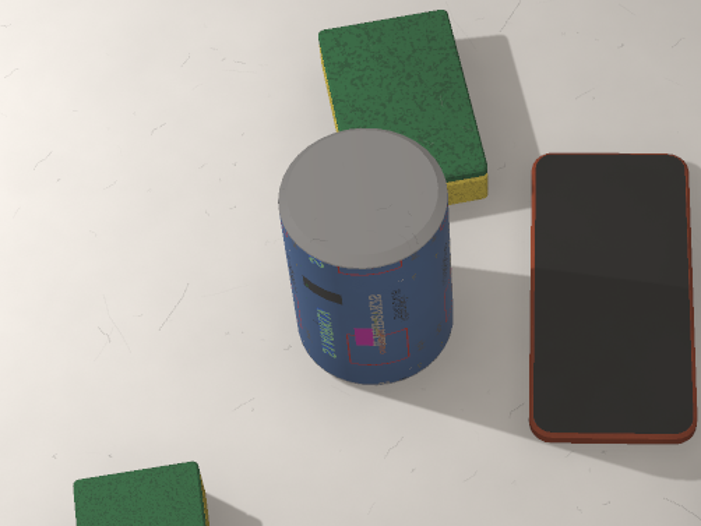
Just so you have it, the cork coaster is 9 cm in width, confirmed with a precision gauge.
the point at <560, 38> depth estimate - 114.2 cm
